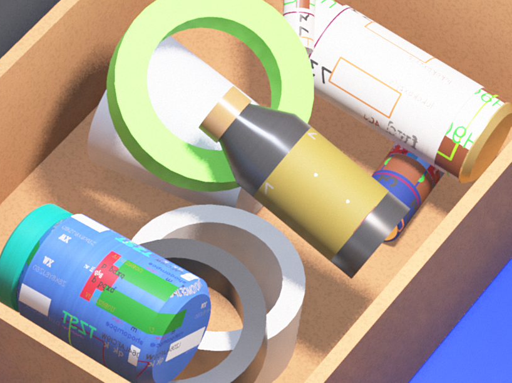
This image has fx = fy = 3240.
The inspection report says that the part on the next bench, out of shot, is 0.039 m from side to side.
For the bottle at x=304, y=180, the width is 0.05 m.
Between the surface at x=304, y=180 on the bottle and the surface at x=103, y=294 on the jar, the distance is 0.14 m.
